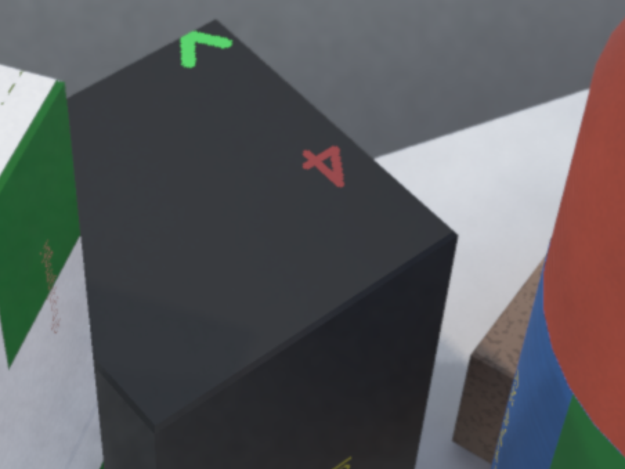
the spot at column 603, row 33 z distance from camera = 39.2 in.
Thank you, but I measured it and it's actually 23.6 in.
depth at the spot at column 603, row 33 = 23.6 in.
